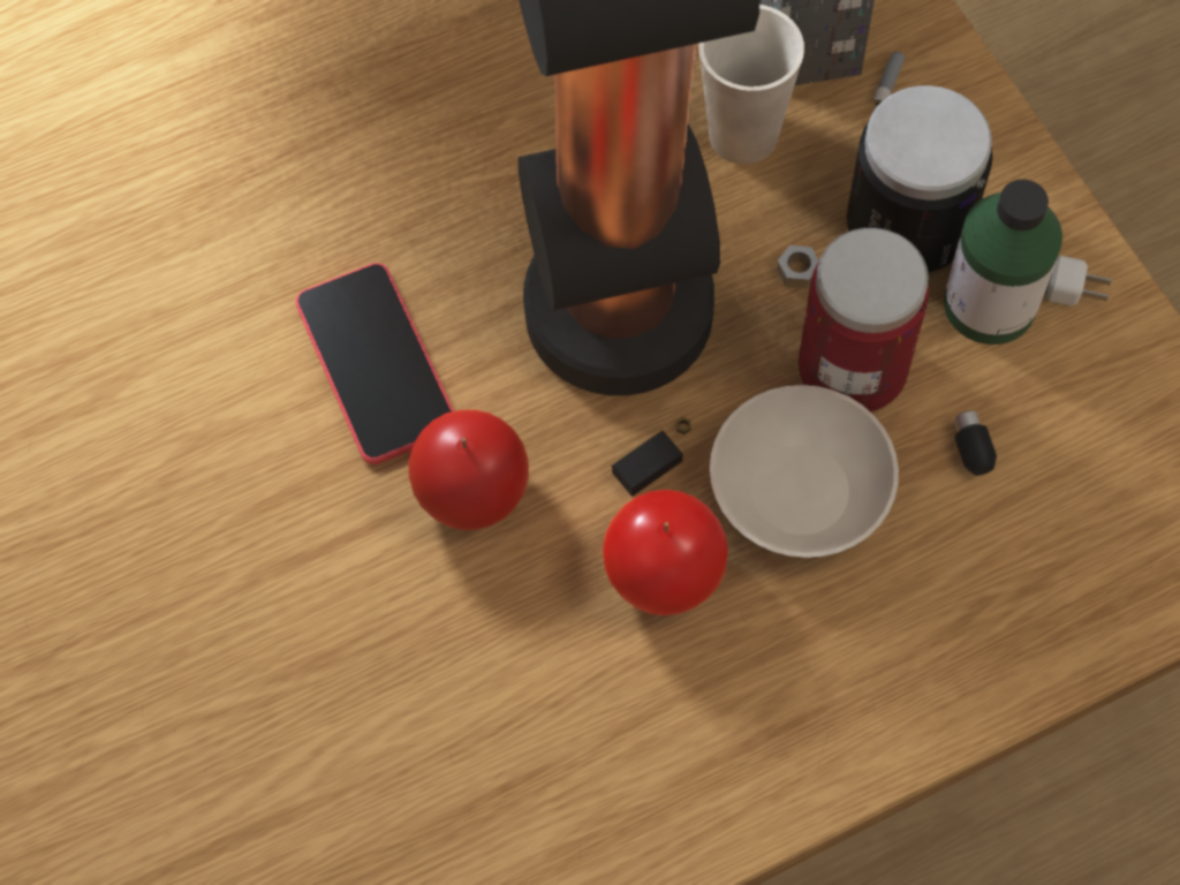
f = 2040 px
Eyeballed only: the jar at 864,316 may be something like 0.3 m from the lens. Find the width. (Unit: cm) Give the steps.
Depth ≈ 127.1 cm
Opposite edges: (808, 302), (918, 332)
Span in pixels = √((918 − 808)² + (332 − 302)²) = 114 px
Actual span = depth × span in pixels ÷ focal length = 127.1 × 114 ÷ 2040 = 7.1 cm
